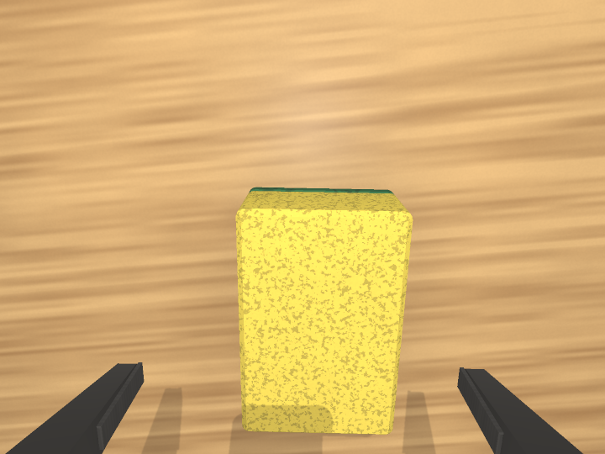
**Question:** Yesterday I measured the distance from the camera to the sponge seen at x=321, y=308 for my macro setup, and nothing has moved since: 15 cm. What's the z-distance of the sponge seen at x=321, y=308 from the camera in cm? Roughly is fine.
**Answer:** 15 cm

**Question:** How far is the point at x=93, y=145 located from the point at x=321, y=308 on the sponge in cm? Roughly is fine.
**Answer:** 11 cm

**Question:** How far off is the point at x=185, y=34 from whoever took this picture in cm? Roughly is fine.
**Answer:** 16 cm

